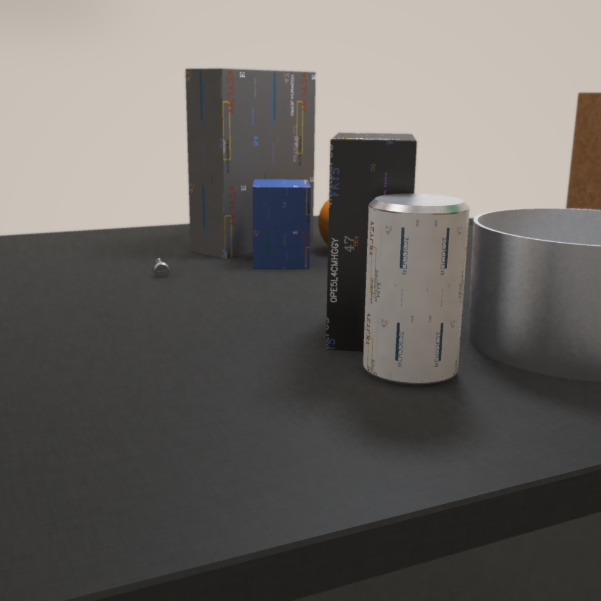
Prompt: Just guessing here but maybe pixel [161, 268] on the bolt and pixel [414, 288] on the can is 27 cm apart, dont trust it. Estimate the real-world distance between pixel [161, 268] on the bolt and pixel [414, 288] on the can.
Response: The distance is about 37.5 cm.

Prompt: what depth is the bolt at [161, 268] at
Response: About 78.6 cm.

